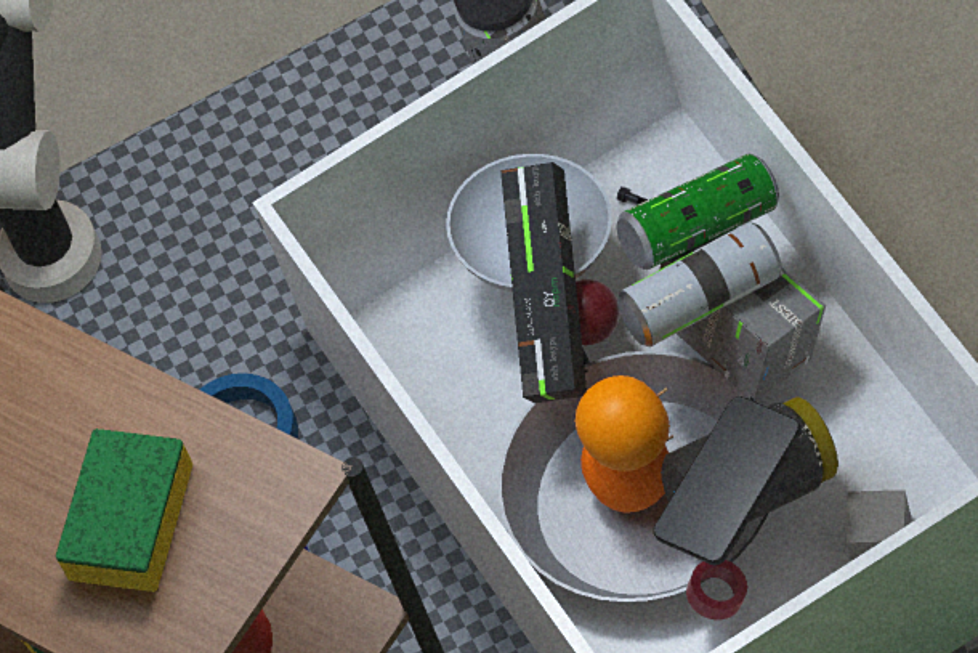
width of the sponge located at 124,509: 8 centimetres
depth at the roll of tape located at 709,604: 415 centimetres
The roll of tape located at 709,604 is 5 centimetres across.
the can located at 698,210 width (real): 5 centimetres
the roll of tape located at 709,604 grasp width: 5 centimetres
